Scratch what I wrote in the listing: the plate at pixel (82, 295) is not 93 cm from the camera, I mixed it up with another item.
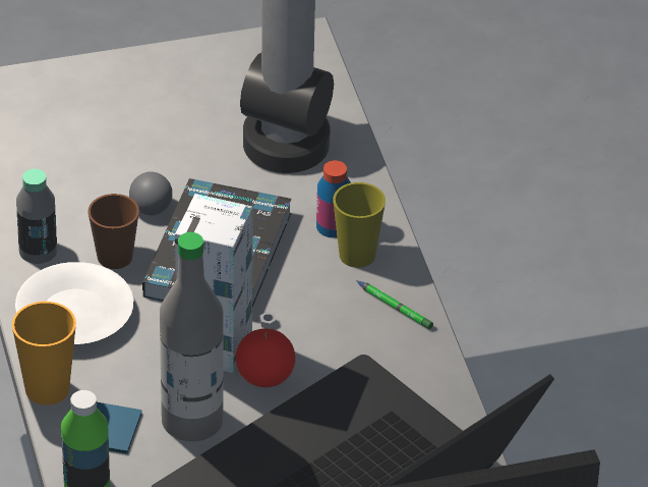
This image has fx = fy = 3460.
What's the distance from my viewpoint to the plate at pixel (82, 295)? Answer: 441 cm
